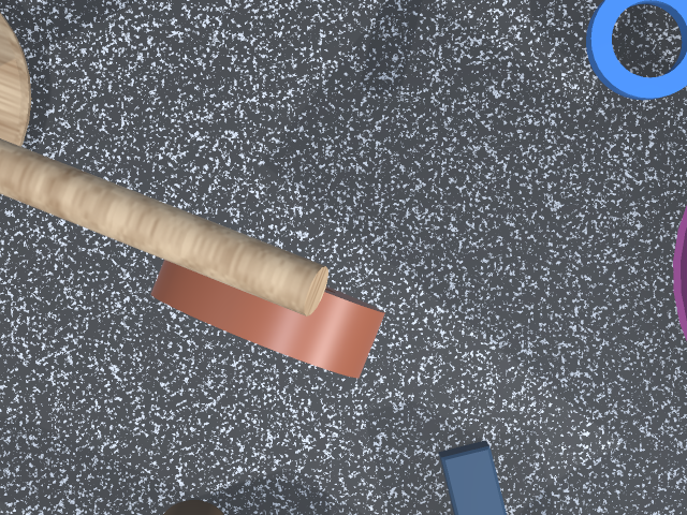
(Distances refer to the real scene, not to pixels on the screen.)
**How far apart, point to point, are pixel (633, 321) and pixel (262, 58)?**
That's roughly 19.2 centimeters.

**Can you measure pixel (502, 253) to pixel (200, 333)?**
My estimate is 13.2 centimeters.

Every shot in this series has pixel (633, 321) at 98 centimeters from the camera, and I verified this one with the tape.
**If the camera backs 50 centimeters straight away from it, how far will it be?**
That would be 148 centimeters.

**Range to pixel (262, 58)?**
It's 97.6 centimeters away.

